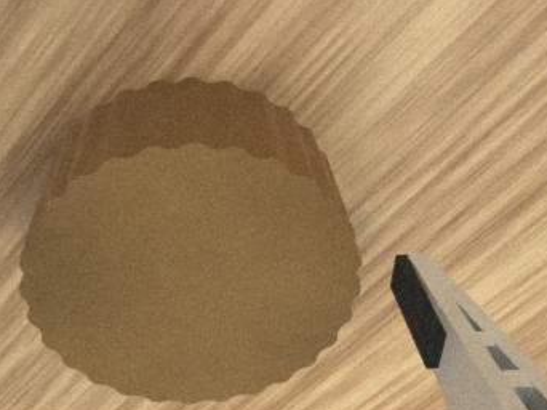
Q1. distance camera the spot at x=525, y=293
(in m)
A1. 0.164 meters or so.

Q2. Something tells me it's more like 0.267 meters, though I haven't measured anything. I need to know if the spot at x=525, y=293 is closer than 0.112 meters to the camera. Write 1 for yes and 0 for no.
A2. 0

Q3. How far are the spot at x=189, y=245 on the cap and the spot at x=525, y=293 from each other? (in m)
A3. About 0.09 meters.

